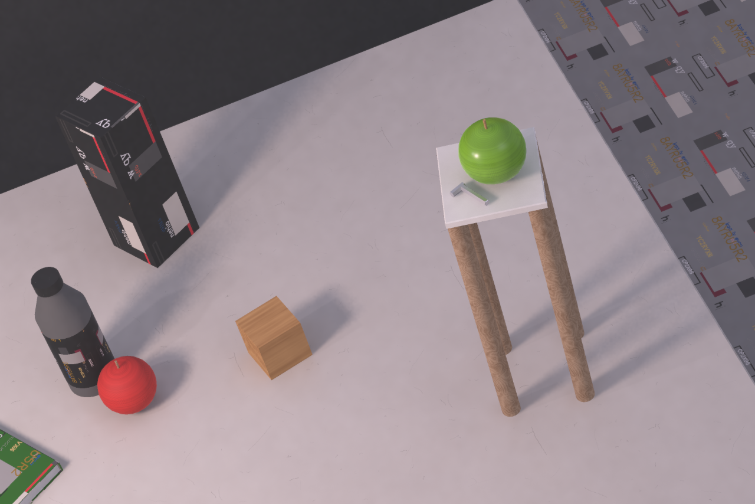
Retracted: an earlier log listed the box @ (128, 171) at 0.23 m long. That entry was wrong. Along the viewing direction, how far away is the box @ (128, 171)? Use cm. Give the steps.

Real span ≈ 21.4 cm
Edges: (90, 85), (168, 257)
Span in pixels = √((168 − 90)² + (257 − 85)²) = 189 px
Focal length ≈ 2210 px
Depth = focal length × real span ÷ span in pixels = 2210 × 21.4 ÷ 189 = 250.2 cm
